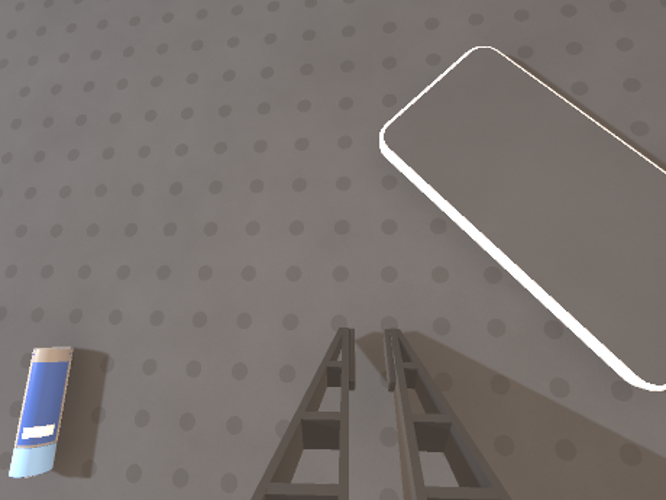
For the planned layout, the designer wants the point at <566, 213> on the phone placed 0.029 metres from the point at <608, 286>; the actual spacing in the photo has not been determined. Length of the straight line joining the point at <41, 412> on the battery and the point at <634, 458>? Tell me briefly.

Looks like 0.231 metres.

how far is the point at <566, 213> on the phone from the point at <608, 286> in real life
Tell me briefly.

Around 0.031 metres, point to point.

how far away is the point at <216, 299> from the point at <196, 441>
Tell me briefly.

Estimated: 0.059 metres.

